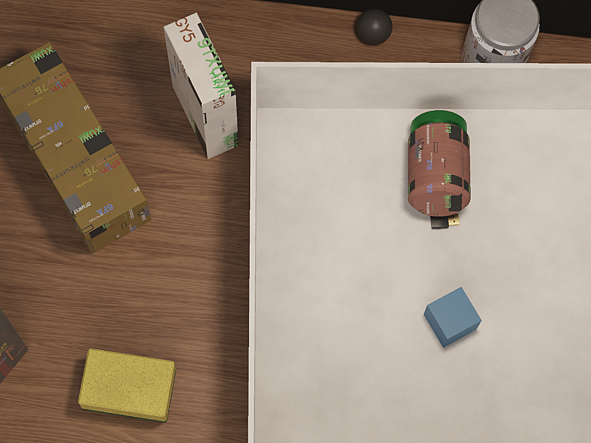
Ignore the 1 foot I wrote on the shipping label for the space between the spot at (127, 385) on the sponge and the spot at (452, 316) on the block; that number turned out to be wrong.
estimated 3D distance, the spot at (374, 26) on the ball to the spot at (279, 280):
1 foot.
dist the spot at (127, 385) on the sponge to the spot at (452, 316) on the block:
1.1 feet.
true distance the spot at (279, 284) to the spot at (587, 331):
1.1 feet.
